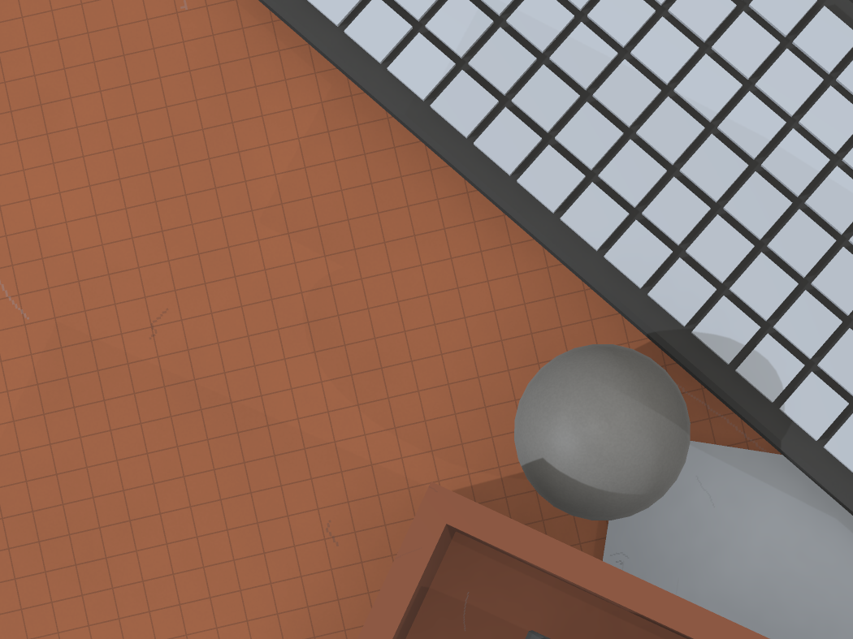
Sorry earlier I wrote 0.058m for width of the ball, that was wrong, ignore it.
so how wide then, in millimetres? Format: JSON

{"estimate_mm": 56}

